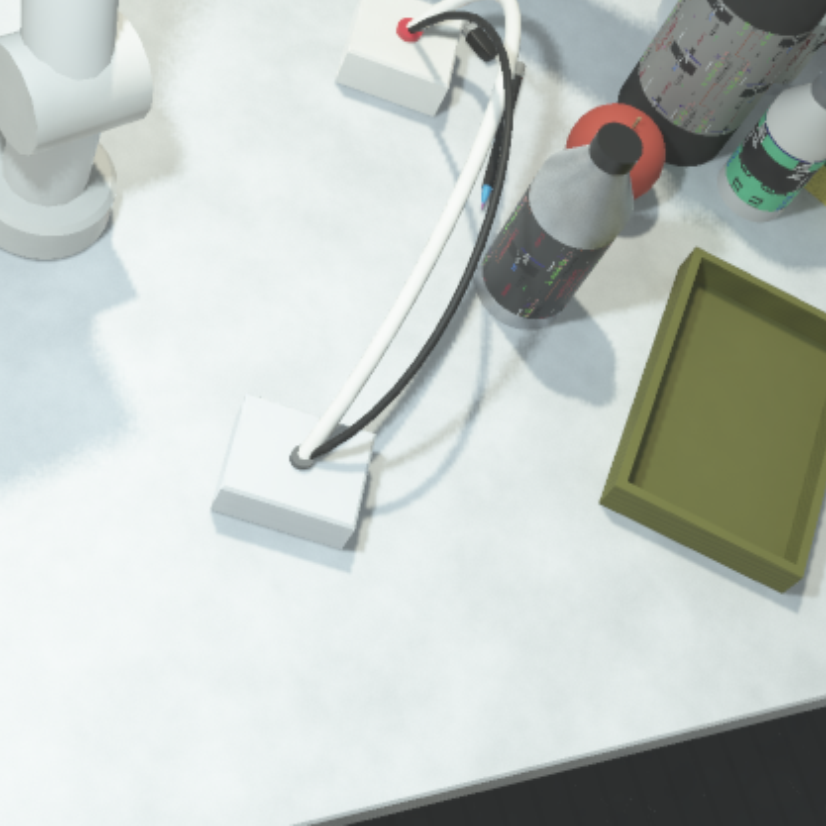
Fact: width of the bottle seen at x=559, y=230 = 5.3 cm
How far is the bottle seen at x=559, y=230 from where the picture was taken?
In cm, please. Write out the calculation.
Real size = 5.3 cm (from the question)
Edge pixels: (523, 196), (604, 250)
Size in pixels = √((604 − 523)² + (250 − 196)²) = 97 px
Focal length ≈ 1770 px
Depth = focal length × real size / size in pixels = 1770 × 5.3 / 97 = 96.7 cm
